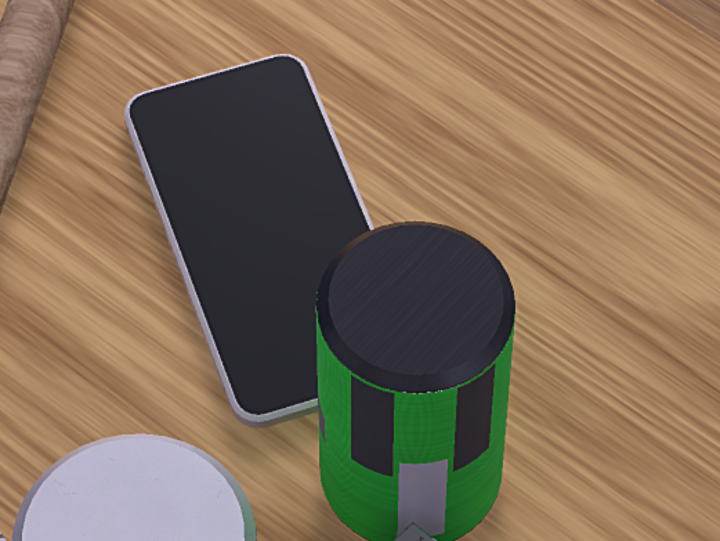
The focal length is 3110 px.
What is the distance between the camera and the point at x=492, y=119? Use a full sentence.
Relative to the camera, the point at x=492, y=119 sits at a depth of 47.7 inches.
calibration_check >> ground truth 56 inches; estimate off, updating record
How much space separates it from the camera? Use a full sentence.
The distance between the lens and the point at x=492, y=119 is 56 inches.
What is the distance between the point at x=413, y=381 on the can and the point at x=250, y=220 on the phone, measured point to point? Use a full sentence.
The distance from the point at x=413, y=381 on the can to the point at x=250, y=220 on the phone is 8.5 inches.
